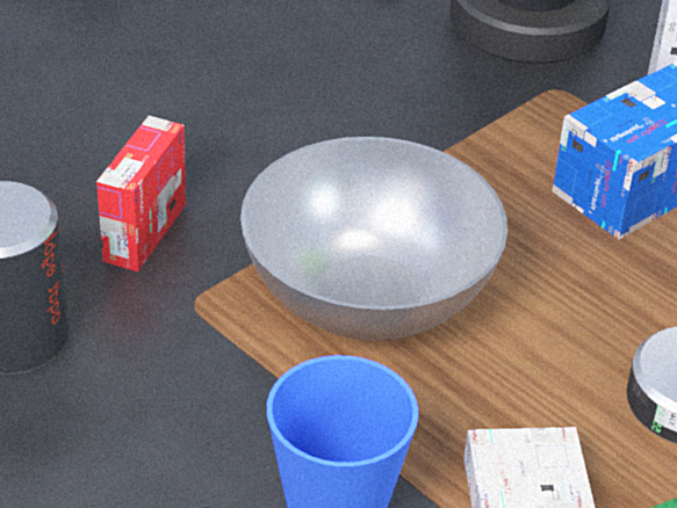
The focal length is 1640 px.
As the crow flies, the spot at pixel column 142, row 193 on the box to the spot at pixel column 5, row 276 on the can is 0.141 meters.
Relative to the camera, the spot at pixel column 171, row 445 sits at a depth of 1.039 meters.
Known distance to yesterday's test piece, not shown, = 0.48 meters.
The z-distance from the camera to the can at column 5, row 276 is 1.018 meters.
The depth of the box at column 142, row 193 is 1.126 meters.
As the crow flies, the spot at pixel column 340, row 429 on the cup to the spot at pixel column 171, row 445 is 0.111 meters.
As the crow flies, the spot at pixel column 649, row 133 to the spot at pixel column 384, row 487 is 0.375 meters.
